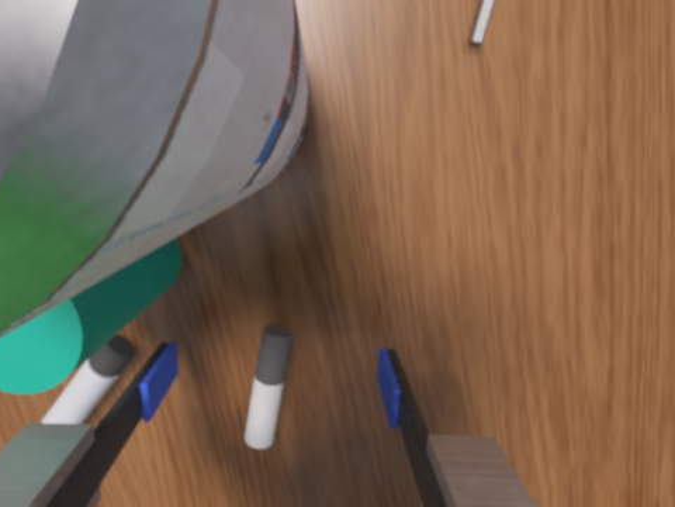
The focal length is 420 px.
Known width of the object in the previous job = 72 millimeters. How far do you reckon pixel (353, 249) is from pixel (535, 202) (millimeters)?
61 millimeters

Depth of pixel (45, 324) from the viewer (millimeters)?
81 millimeters

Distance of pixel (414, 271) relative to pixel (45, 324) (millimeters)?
108 millimeters

